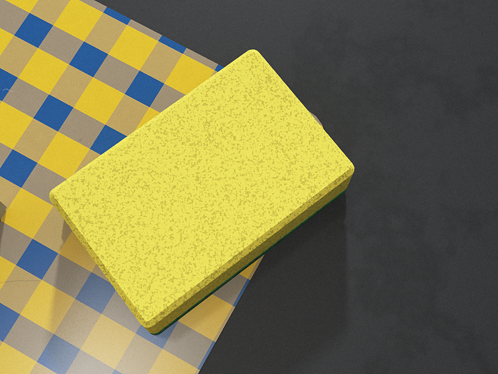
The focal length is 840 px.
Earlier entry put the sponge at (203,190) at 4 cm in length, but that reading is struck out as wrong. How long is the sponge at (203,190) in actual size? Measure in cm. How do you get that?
Depth: about 31.1 cm
Endpoints: (98, 267), (309, 112)
Size in the image = sqrt((309 - 98)^2 + (267 - 112)^2) = 262 px
True size = depth * size in the image / focal length = 31.1 * 262 / 840 = 9.7 cm
